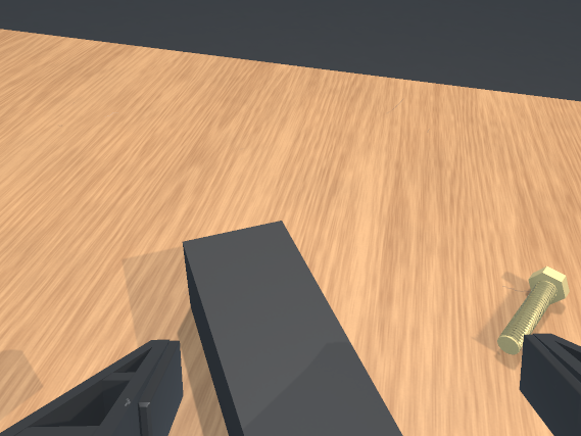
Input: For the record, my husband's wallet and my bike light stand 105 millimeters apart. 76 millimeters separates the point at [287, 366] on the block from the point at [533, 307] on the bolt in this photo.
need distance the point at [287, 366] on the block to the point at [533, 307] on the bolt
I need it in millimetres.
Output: Using the given value, 76 millimeters.
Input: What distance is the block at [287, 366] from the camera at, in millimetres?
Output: 104 millimeters.
